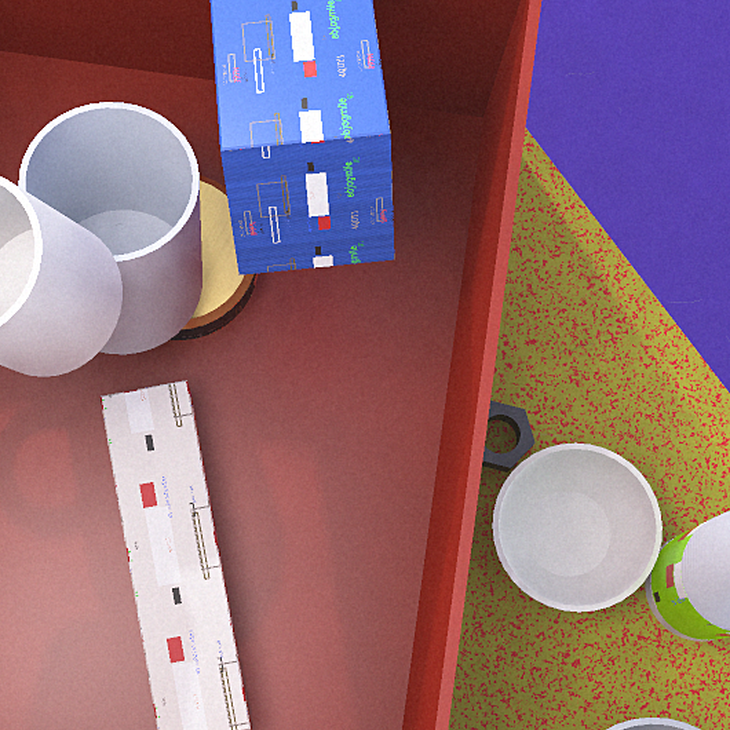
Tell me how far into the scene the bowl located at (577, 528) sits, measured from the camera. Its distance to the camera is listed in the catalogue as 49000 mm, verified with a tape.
I think there's been a mix-up: it looks like 965 mm, not 49000 mm.

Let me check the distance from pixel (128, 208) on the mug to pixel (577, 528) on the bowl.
288 mm.

